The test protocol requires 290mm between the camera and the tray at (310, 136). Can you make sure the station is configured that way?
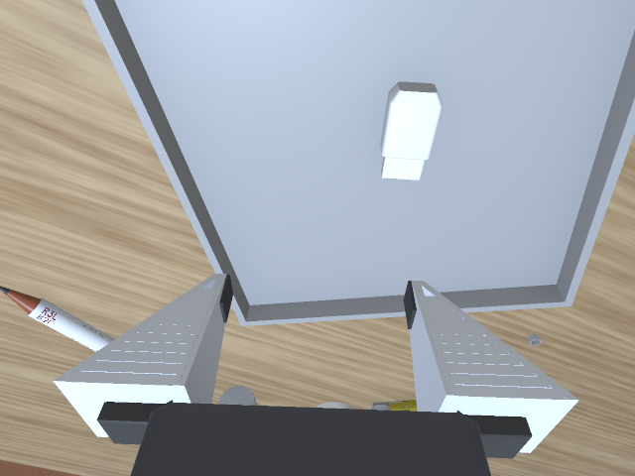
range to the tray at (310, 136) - 240mm
